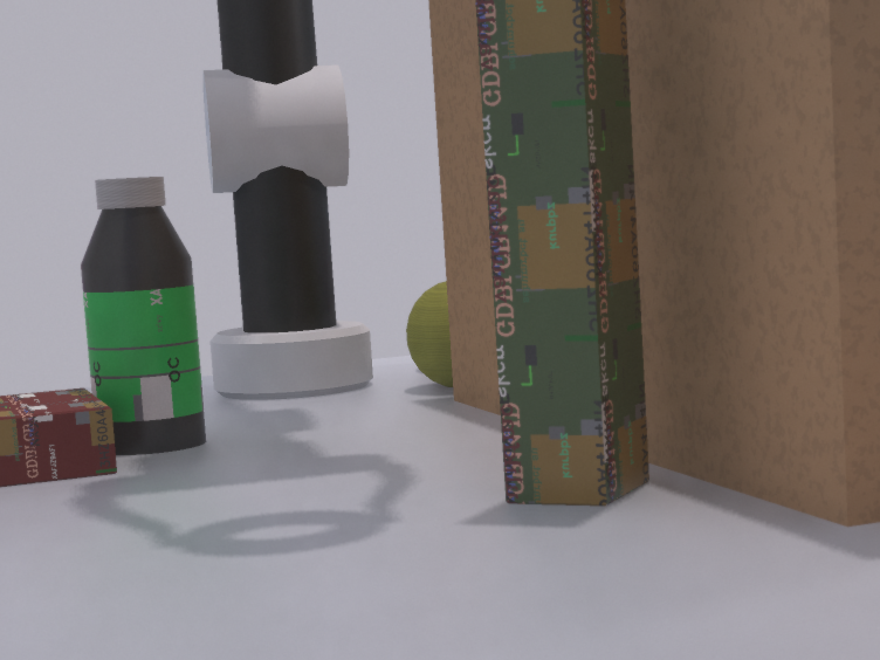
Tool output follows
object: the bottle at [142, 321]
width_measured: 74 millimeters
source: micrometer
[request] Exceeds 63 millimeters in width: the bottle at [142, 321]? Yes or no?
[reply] Yes.
